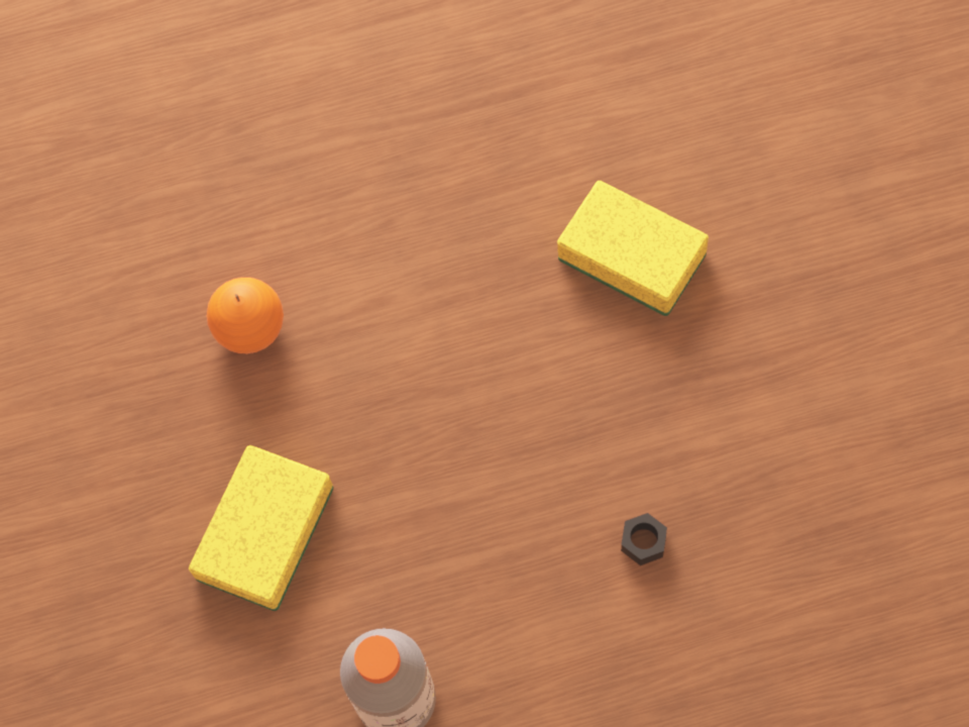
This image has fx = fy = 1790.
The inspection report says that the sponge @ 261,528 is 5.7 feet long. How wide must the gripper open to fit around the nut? 0.1 feet
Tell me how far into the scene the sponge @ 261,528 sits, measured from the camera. 4.4 feet
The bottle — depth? 4 feet
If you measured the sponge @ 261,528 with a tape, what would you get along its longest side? About 0.4 feet, going by the photo. Is 5.7 feet a typo?
